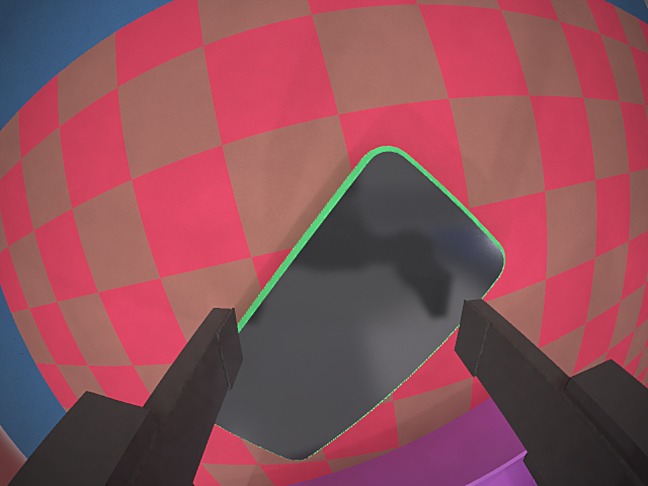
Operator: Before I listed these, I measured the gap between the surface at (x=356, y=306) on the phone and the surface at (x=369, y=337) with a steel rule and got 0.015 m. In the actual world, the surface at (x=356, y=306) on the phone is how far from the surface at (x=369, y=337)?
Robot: 0.015 m
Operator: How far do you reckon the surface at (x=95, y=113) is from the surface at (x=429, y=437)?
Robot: about 0.24 m
